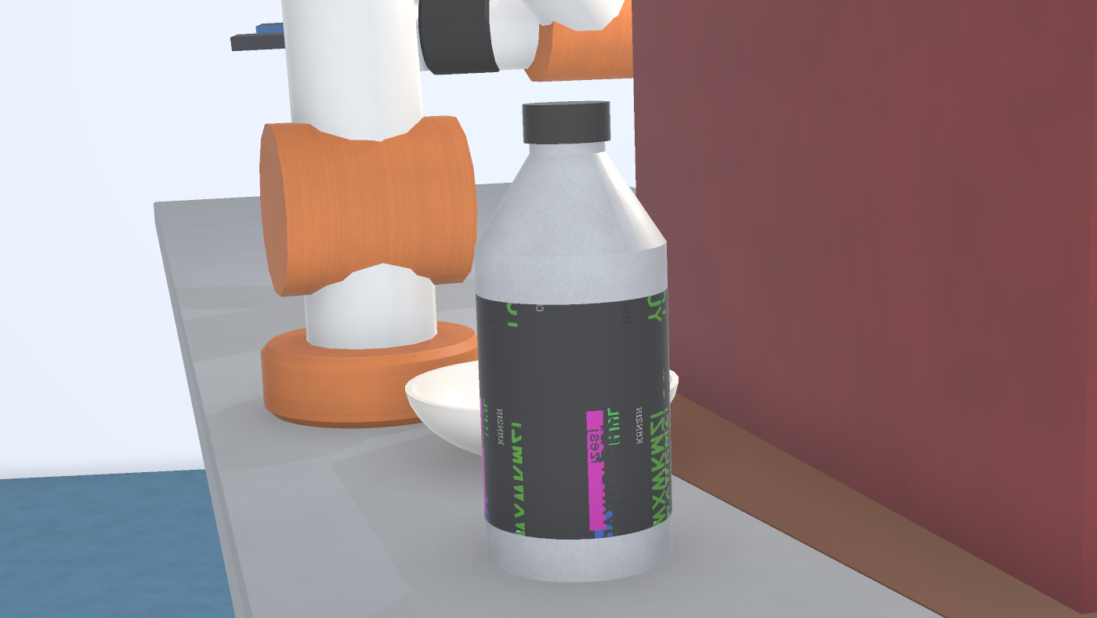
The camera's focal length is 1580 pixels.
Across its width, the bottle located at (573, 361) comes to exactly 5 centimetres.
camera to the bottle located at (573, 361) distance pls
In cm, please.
40 centimetres
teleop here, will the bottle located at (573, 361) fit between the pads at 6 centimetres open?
yep
